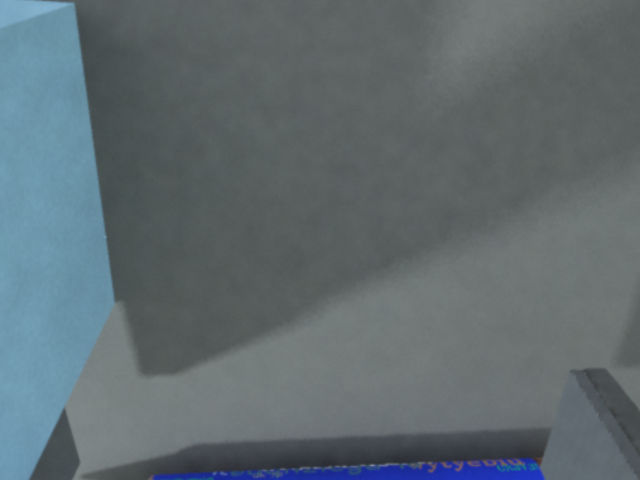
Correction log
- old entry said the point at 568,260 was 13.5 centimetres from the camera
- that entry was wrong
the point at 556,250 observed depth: 9.9 centimetres
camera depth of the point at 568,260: 10 centimetres
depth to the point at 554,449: 9.5 centimetres
